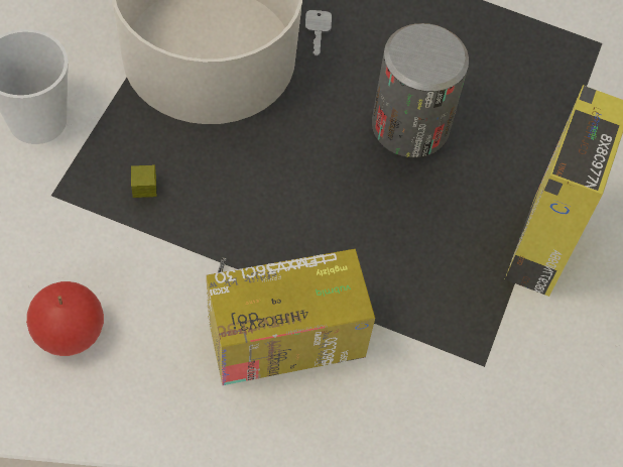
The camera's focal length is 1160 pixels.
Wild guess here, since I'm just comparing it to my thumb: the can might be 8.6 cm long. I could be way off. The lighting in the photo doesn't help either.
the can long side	12.4 cm
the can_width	7 cm
